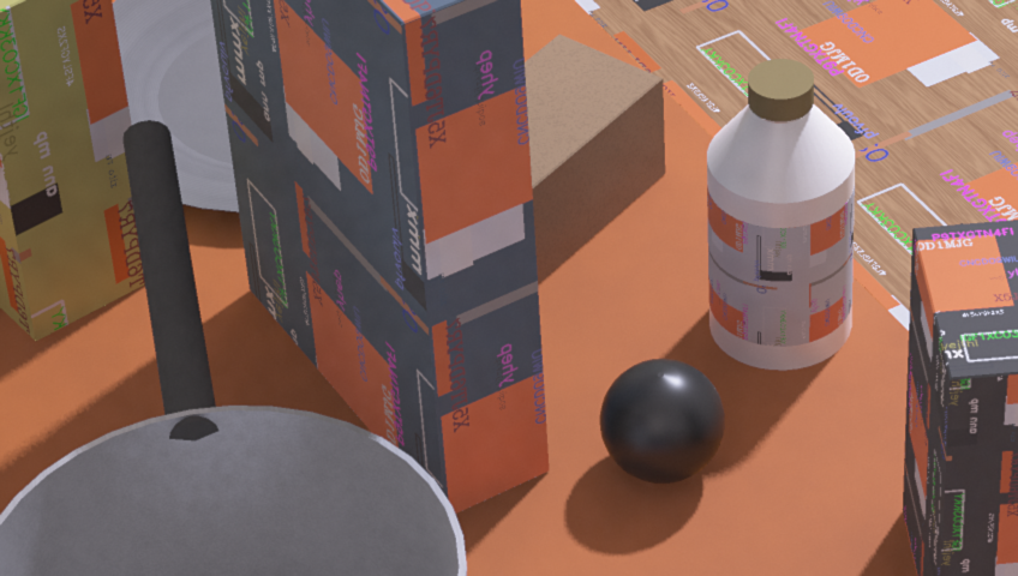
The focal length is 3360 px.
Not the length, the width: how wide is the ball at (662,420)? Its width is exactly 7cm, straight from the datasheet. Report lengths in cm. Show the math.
True size ≈ 7.0 cm, as given
There's nothing to calculate: the width is 7.0 cm.
